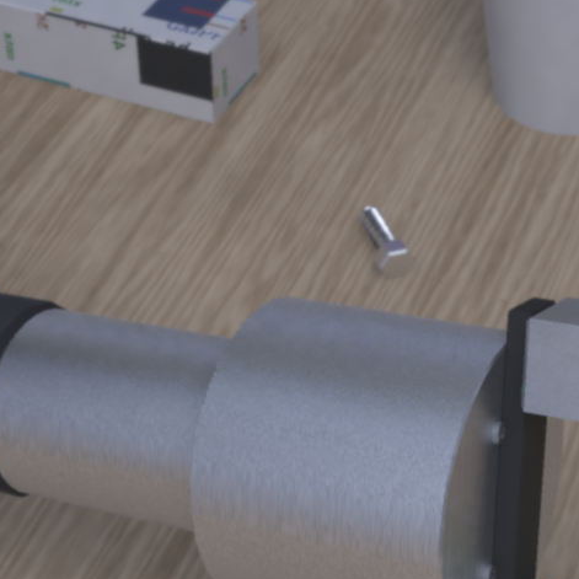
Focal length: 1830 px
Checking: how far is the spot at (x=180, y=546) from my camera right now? About 0.584 metres.
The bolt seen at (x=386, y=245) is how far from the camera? It's 0.682 metres away.
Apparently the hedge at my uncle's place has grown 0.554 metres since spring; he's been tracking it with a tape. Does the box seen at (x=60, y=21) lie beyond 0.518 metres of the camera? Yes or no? yes
